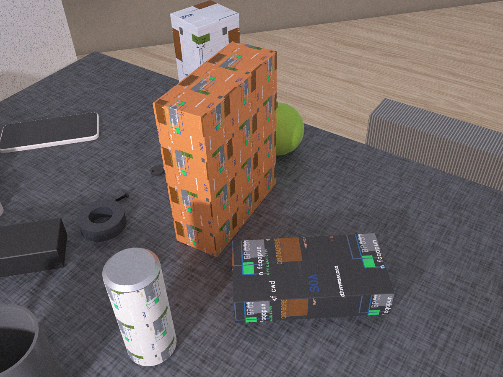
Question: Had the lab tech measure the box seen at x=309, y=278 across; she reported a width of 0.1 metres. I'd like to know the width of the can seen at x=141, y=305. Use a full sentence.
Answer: The span of the can seen at x=141, y=305 from edge to edge is 0.052 metres.

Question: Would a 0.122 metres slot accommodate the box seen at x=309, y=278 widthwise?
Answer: Yes

